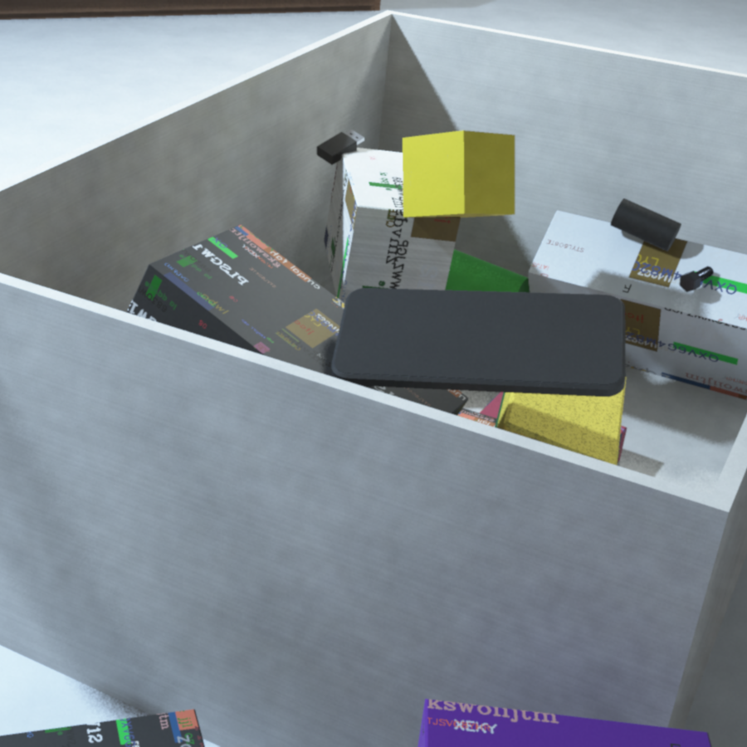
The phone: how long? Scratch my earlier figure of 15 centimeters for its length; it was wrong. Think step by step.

Depth: about 65.0 cm
Edge pixels: (338, 333), (624, 346)
Span in the image = sqrt((624 - 338)^2 + (346 - 333)^2) = 286 px
Focal length: about 1260 px
True span = depth * span in the image / focal length = 65.0 * 286 / 1260 = 14.8 cm
